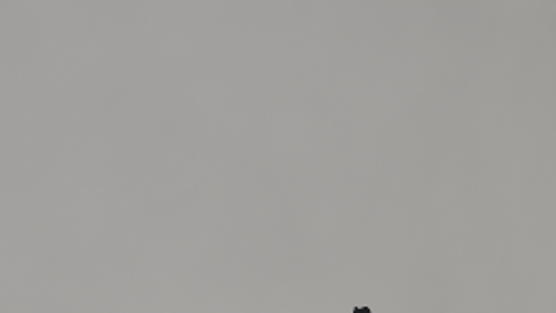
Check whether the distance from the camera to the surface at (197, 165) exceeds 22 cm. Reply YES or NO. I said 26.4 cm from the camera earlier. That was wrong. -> NO
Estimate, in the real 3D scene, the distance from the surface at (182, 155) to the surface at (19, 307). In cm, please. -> 6.5 cm
